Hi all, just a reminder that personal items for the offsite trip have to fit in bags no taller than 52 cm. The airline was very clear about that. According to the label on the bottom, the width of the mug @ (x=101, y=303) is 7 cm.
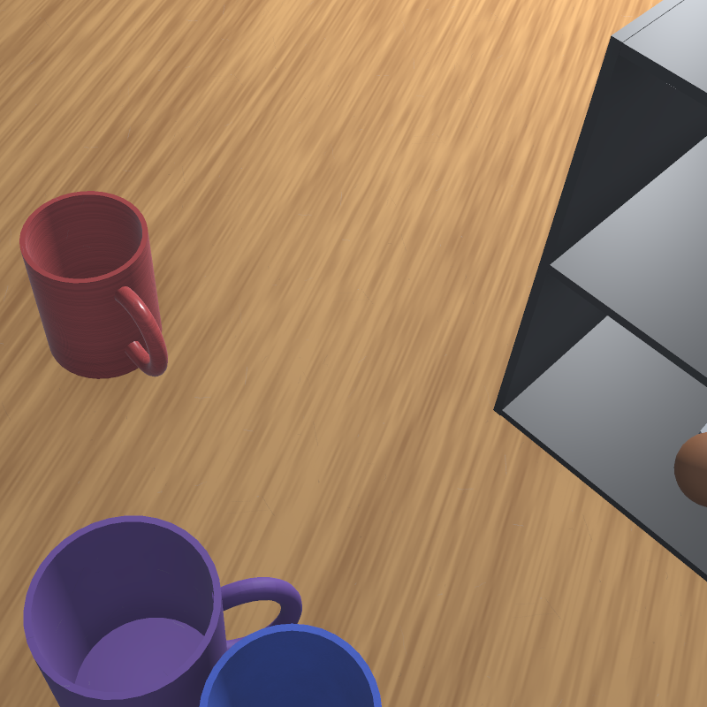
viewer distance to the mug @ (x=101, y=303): 60 cm
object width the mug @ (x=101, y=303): 7 cm
